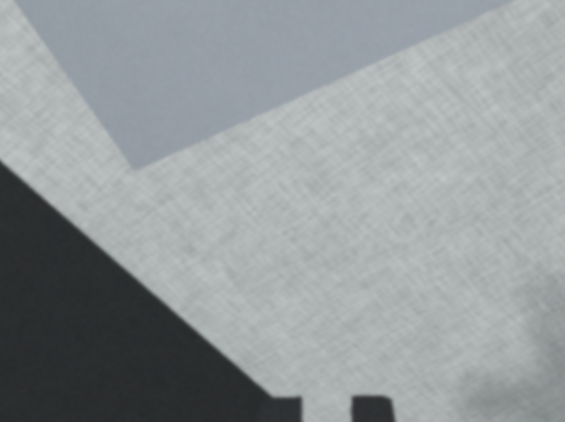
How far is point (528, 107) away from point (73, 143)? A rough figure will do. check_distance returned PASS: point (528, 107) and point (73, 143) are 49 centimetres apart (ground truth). 49 centimetres
